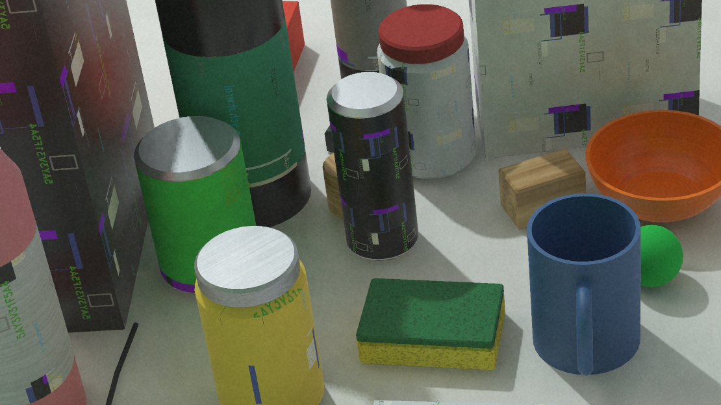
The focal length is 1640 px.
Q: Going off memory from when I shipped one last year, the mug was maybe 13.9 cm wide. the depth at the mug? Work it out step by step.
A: Physical span ~ 7.0 cm
Edges: (530, 284), (640, 284)
Span in pixels = 640 - 530 = 110 px
Depth = focal length * physical span / span in pixels = 1640 * 7.0 / 110 = 104.4 cm
